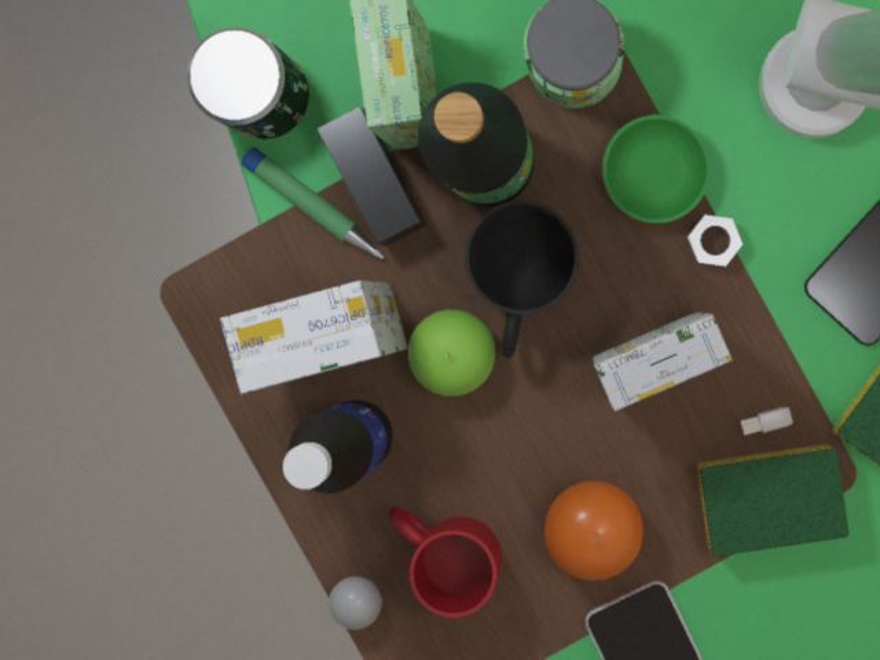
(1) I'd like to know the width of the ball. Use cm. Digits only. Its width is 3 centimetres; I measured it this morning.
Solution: 3
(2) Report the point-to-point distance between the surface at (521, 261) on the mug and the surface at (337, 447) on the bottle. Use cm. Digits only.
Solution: 18.6
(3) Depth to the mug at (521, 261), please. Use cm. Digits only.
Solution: 90.9
